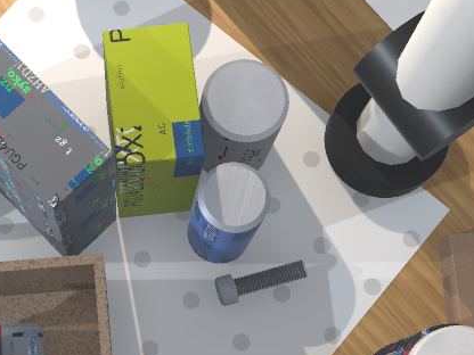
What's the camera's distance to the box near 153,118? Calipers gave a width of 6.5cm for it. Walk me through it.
Actual span = 6.5 cm (from the question)
Opposite edges: (108, 125), (200, 115)
Apparent span = √((200 - 108)² + (125 - 115)²) = 93 px
Focal length ≈ 1040 px
Depth = focal length × actual span / apparent span = 1040 × 6.5 / 93 = 72.7 cm
